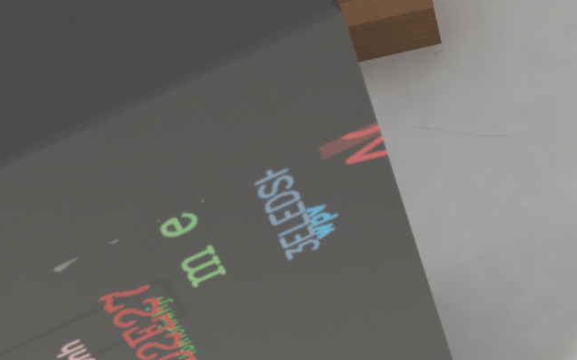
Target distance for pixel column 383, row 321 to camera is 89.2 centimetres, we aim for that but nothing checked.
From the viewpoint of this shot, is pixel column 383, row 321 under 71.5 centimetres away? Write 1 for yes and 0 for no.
1
